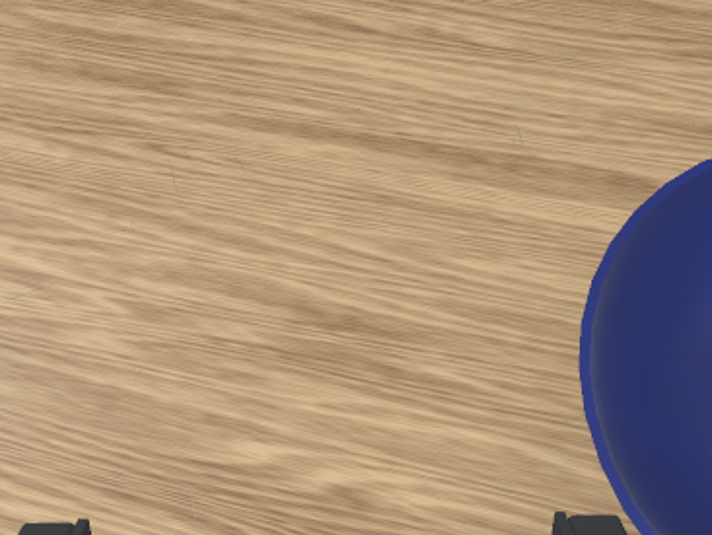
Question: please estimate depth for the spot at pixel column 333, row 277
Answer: 29.1 cm.

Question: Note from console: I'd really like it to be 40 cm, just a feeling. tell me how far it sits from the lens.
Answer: 29.1 cm.

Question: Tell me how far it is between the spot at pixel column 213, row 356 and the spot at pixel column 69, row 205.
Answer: 9.1 cm.

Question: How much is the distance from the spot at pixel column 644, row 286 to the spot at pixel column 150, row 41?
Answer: 22.9 cm.

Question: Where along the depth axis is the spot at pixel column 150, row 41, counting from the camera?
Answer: 34.5 cm.

